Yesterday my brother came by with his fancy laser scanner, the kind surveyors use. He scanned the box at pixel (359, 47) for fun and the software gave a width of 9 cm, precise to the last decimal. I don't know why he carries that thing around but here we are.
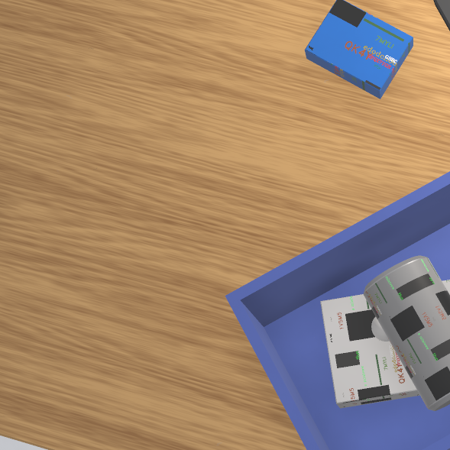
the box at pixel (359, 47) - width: 9 cm
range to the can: 100 cm
